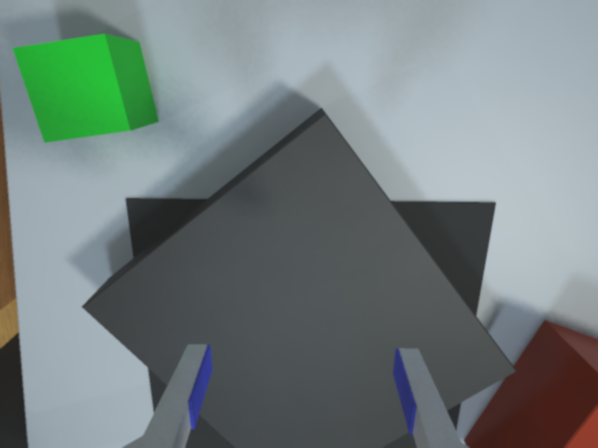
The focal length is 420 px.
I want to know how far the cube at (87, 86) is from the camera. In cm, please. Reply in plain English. About 19.6 cm from the camera.
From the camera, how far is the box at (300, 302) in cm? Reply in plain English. Around 23.7 cm.
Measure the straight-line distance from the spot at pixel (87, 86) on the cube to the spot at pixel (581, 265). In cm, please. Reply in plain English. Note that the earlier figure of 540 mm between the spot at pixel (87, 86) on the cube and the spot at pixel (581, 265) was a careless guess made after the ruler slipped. Straight line: 31.1 cm.
